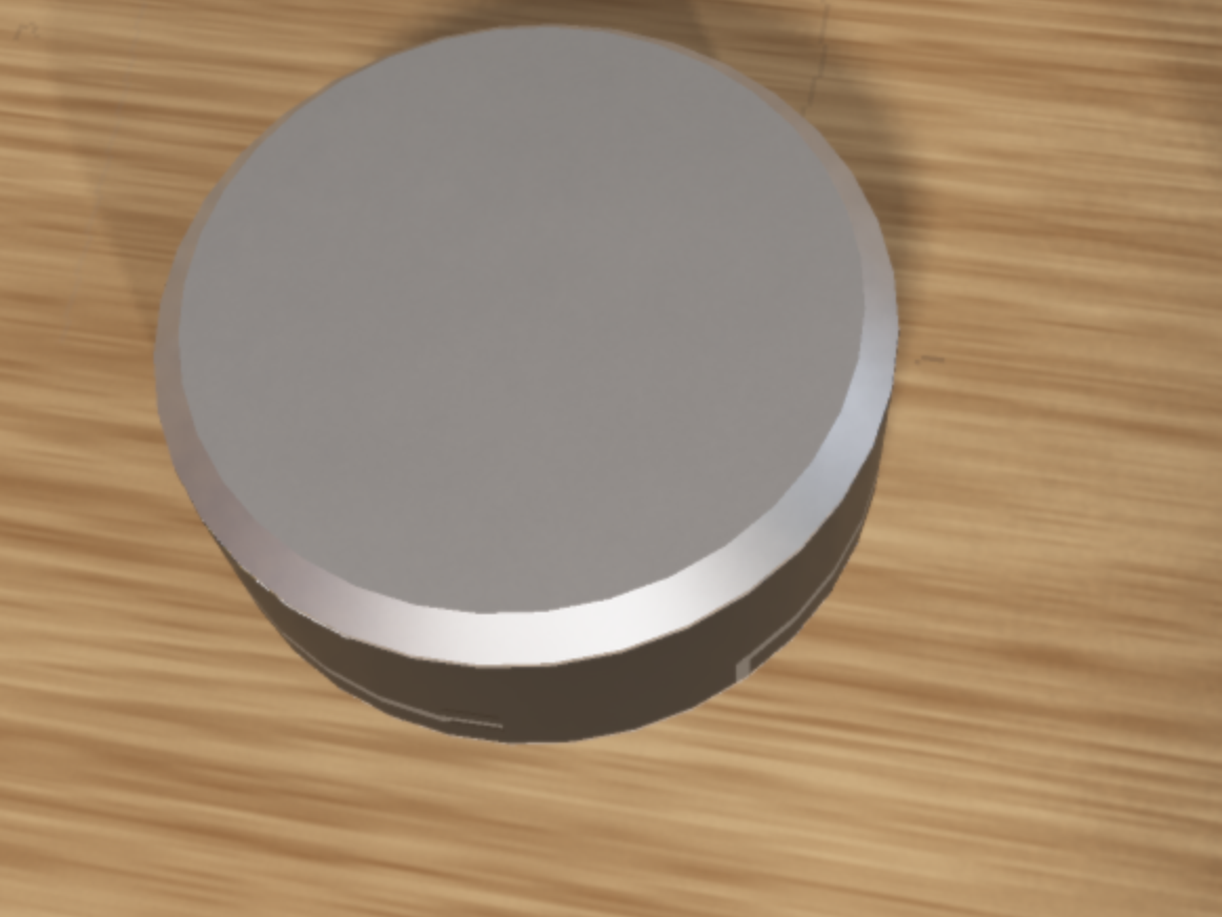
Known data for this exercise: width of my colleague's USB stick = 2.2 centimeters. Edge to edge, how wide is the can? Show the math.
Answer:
Depth ≈ 19.1 cm
Opposite edges: (159, 329), (883, 433)
Span in pixels = √((883 − 159)² + (433 − 329)²) = 731 px
Focal length ≈ 1730 px
Actual span = depth × span in pixels / focal length = 19.1 × 731 / 1730 = 8.1 cm
